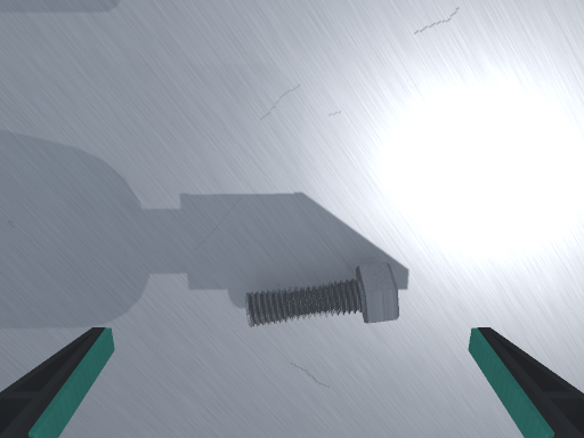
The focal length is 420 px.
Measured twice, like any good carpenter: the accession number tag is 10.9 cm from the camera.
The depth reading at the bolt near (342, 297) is 11.6 cm.
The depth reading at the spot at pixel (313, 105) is 11.1 cm.
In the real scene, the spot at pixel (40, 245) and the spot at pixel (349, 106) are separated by 9.5 cm, point to point.
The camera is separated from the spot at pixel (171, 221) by 12 cm.
